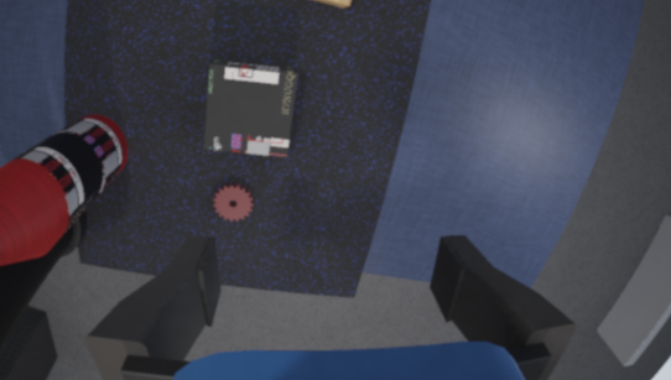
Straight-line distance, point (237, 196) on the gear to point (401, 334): 155.7 cm.
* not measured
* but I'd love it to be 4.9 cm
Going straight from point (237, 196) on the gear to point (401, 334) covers 155.7 cm.
